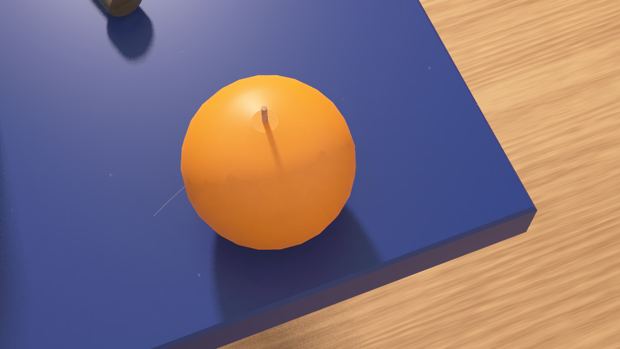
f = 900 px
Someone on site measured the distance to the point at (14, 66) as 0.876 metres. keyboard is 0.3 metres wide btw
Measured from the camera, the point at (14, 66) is 0.876 metres away.
